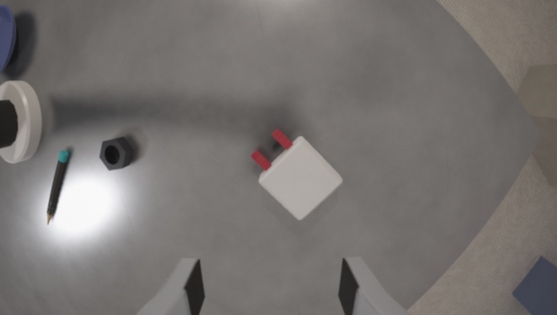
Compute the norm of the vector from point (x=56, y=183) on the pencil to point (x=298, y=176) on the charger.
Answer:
~23.9 centimetres.
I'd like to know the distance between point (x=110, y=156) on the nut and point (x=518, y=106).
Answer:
~38.9 centimetres.
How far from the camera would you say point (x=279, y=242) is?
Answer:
~22.9 centimetres.
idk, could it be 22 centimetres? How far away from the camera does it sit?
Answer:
~22.9 centimetres.
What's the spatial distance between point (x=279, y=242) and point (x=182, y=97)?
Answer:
~14.4 centimetres.
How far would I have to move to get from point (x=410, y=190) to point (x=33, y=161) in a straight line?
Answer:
~38.2 centimetres.
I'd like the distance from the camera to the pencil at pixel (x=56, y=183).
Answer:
~21.5 centimetres.
